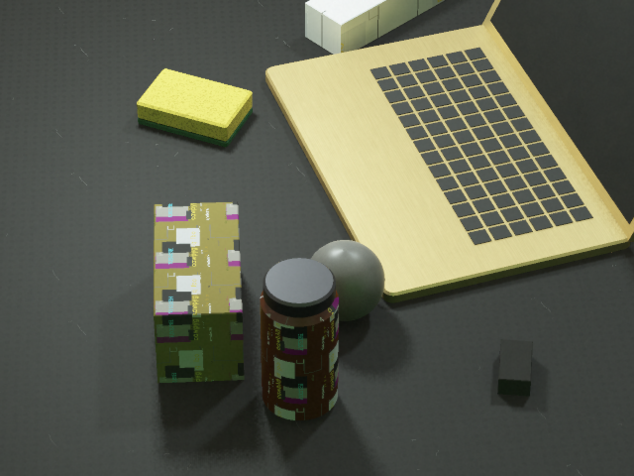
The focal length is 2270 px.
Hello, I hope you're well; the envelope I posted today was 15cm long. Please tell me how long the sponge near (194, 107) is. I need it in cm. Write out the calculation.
Distance ≈ 206.3 cm
Endpoints: (144, 94), (245, 121)
Apparent span = sqrt((245 - 144)^2 + (121 - 94)^2) = 105 px
True span = distance * apparent span / focal length = 206.3 * 105 / 2270 = 9.5 cm
